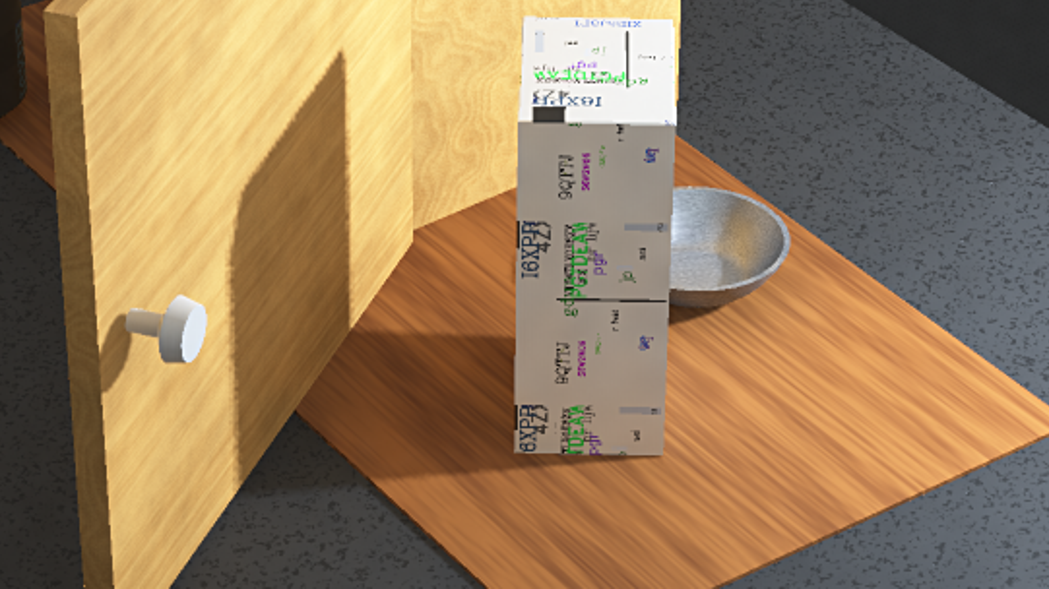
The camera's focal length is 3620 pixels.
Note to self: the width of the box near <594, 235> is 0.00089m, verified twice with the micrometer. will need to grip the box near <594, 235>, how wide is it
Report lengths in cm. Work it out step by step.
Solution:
0.00089m can't be right, so I'll go by the picture.
Depth ≈ 158.6 cm
Endpoints: (516, 235), (669, 237)
Apparent size = √((669 − 516)² + (237 − 235)²) = 153 px
True size = depth × apparent size / focal length = 158.6 × 153 / 3620 = 6.7 cm
